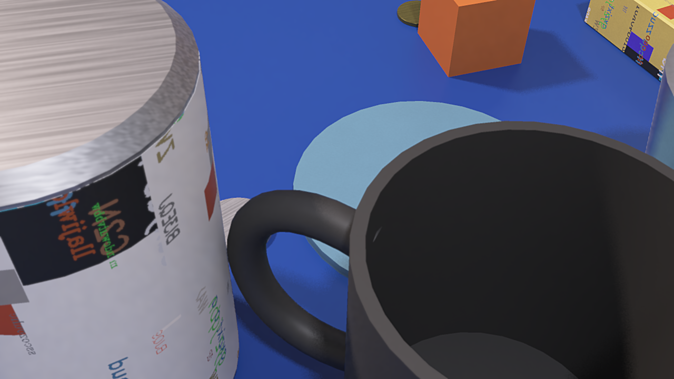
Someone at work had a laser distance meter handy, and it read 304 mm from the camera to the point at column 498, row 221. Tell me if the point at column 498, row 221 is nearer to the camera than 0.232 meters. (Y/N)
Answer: N.
